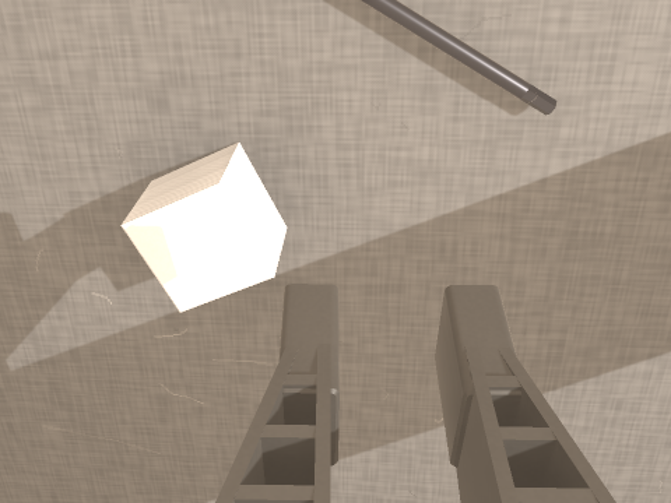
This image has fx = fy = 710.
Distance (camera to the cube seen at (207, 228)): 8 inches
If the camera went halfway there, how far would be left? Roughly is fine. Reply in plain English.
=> It works out to 4 inches.
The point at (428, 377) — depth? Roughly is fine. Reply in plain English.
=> The depth is 11 inches.
